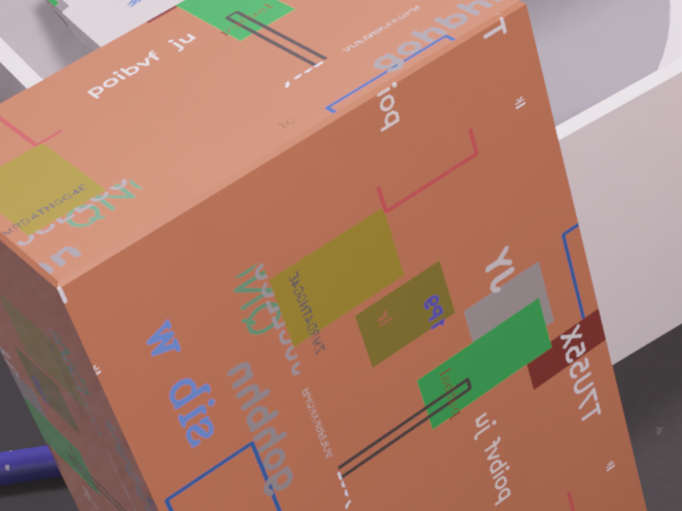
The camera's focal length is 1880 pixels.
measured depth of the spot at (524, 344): 35.8 centimetres
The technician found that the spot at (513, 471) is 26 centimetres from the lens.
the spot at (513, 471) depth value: 26 centimetres
